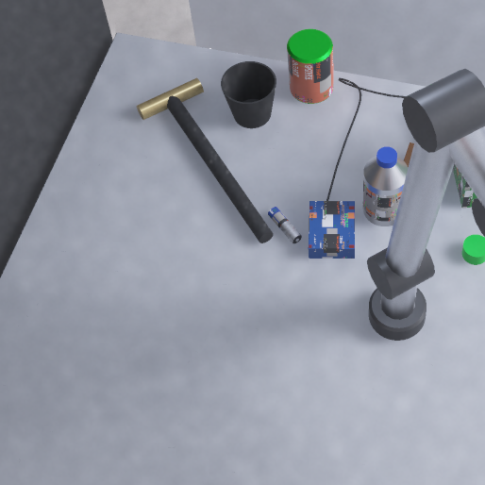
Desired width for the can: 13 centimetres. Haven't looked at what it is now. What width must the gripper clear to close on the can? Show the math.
Depth ≈ 172.3 cm
Edge pixels: (288, 67), (332, 65)
Apparent span = √((332 - 288)² + (67 - 65)²) = 44 px
Focal length ≈ 1070 px
True span = depth · apparent span / focal length = 172.3 · 44 / 1070 = 7.1 cm
